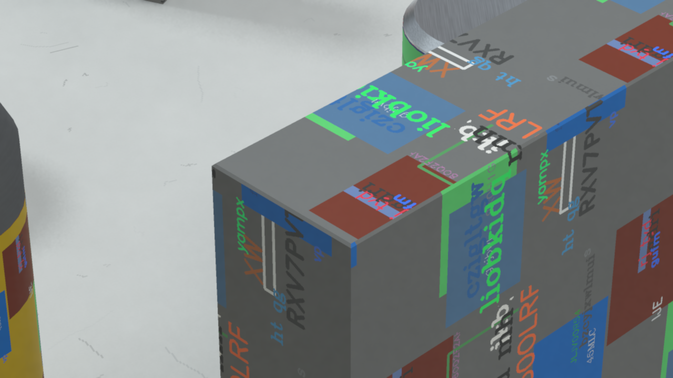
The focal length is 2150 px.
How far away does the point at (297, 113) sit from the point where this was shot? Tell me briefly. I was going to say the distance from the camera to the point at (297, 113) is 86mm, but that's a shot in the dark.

Estimated at 959mm.

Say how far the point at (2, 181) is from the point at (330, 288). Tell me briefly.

Estimated: 114mm.

